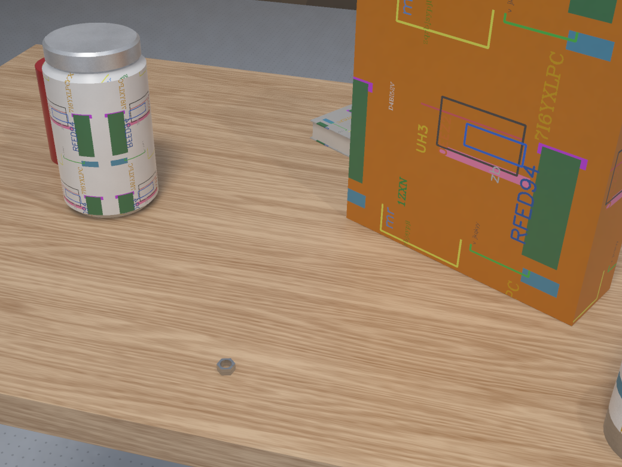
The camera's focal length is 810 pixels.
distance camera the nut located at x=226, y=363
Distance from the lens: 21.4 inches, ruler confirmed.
21.4 inches.
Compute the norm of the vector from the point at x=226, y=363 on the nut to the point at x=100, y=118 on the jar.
9 inches.
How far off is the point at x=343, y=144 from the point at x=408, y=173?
7 inches.
